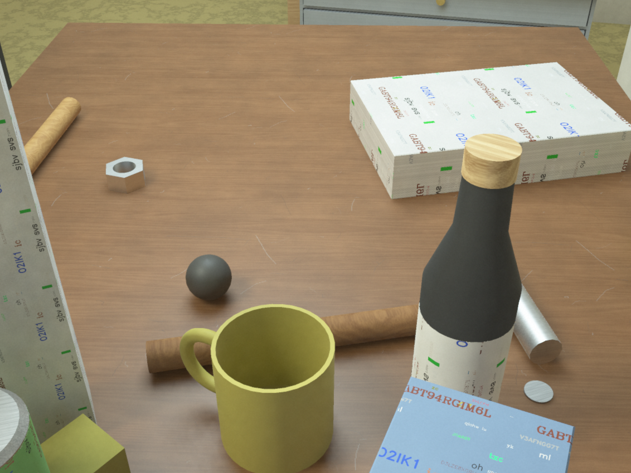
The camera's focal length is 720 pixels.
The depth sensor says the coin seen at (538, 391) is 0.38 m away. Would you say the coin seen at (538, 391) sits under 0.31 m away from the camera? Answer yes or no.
no
